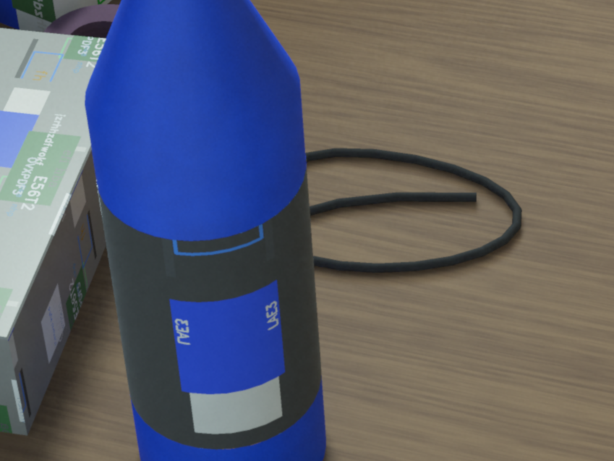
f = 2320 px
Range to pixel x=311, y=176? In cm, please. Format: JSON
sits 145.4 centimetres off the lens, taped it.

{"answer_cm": 145.4}

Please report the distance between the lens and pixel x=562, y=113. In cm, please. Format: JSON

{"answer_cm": 148.5}

